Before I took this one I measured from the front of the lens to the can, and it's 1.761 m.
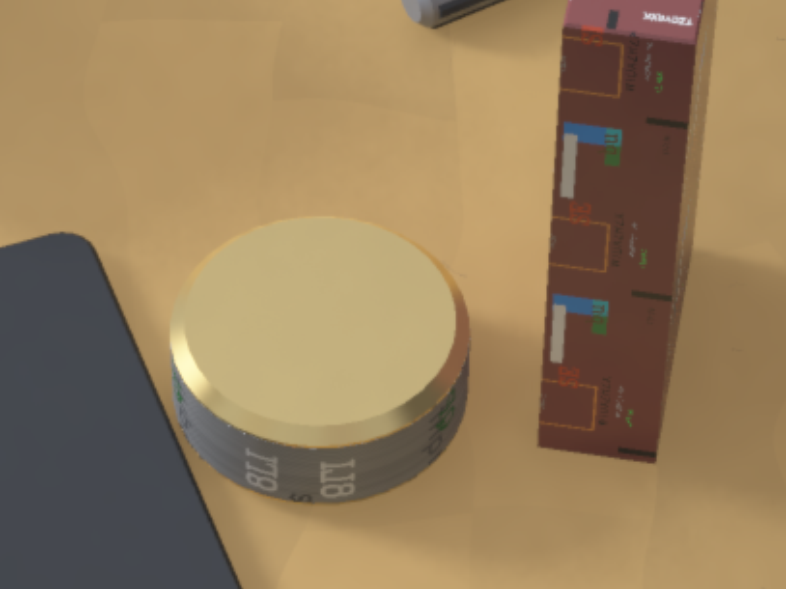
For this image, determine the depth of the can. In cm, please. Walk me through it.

Depth ≈ 176.1 cm (your figure)
Answer: 176.1 cm
